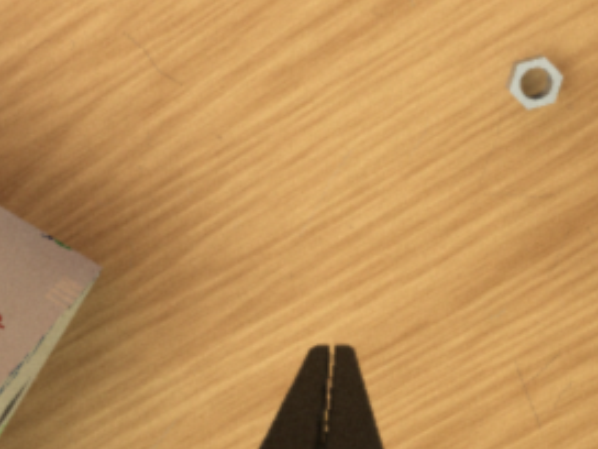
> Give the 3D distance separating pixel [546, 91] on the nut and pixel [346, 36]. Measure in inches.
2.3 inches
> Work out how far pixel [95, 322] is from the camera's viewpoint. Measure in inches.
9.4 inches
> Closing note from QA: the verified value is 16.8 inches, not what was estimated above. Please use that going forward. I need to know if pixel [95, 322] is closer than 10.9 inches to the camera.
nope
